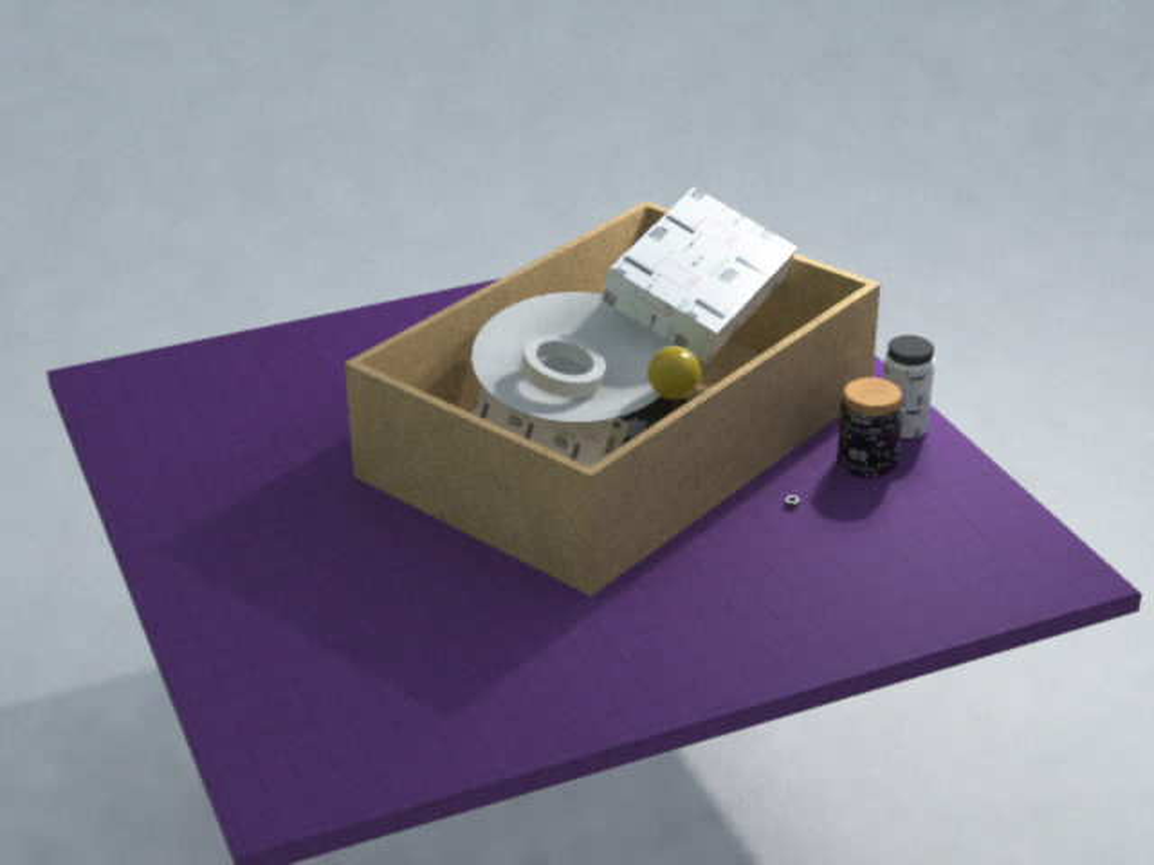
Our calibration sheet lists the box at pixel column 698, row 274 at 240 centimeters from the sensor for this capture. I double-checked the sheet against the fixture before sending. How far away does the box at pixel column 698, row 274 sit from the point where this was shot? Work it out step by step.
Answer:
Depth = 240.0 cm (as stated)
No estimate is needed, so the answer is 240.0 cm.
